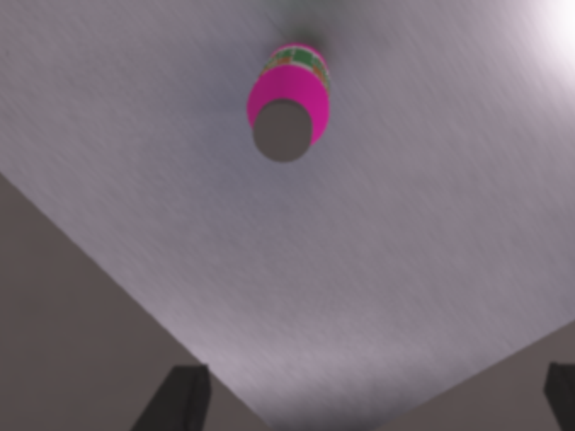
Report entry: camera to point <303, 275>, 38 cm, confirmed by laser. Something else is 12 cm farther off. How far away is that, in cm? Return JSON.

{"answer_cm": 50}

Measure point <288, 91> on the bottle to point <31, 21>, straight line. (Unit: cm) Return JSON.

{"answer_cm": 17.2}

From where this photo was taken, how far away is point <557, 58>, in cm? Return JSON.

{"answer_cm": 31.5}

